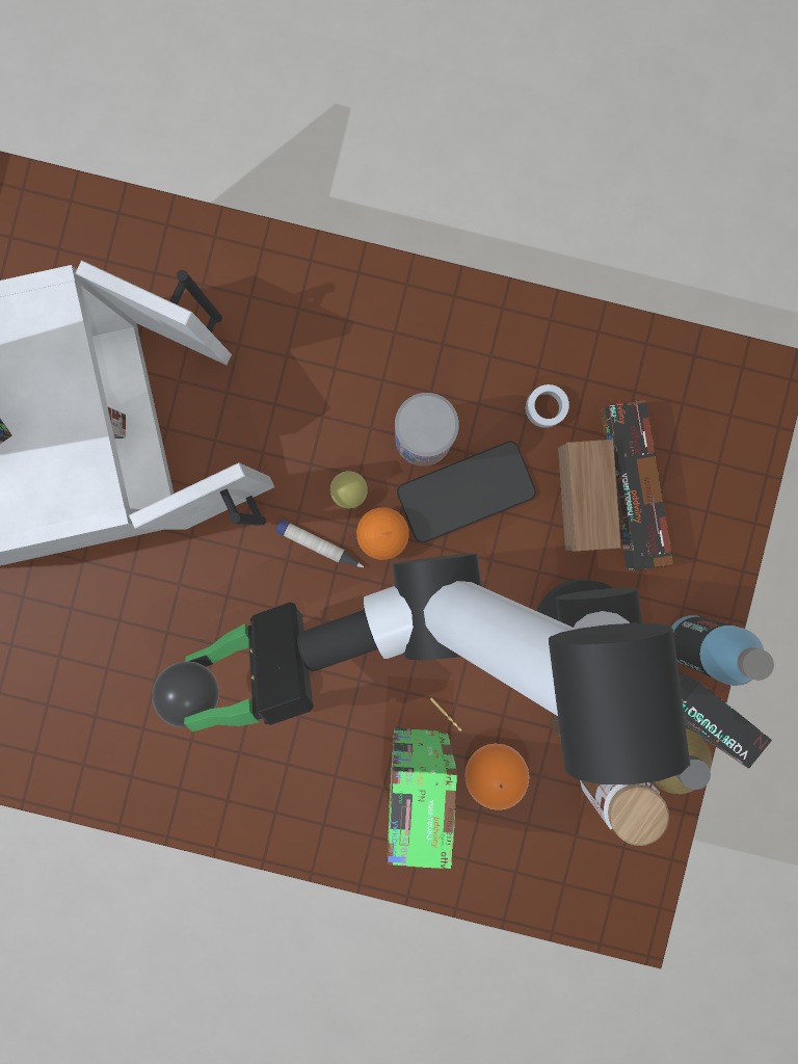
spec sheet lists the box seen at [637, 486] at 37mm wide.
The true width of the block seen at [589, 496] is 49mm.
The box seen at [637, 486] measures 37mm across.
